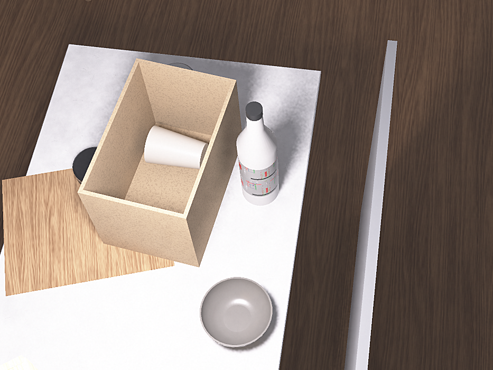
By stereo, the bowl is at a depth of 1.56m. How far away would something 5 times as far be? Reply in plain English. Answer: That comes to 7.8m.
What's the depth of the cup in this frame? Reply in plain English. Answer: The distance between the lens and the cup is 1.65m.
